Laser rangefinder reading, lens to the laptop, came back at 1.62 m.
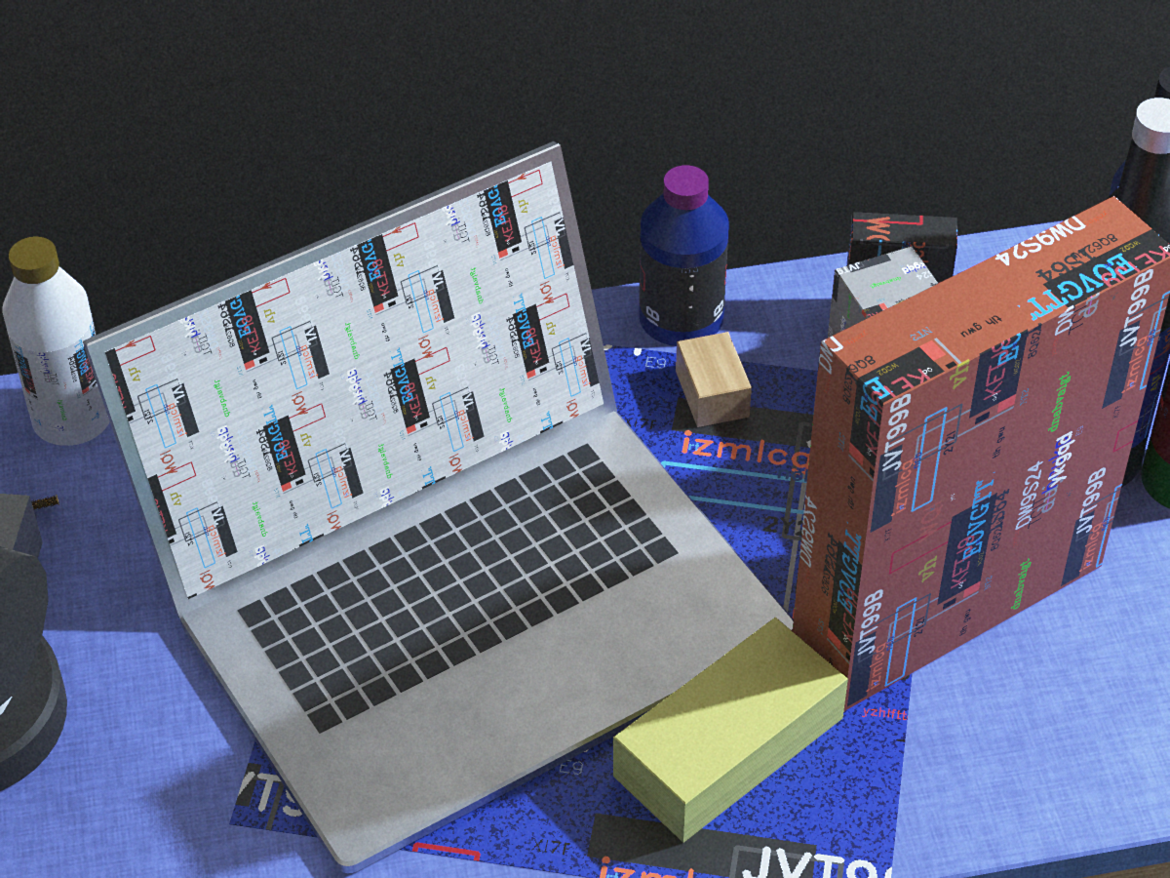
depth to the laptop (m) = 1.62
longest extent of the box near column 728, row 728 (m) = 0.14
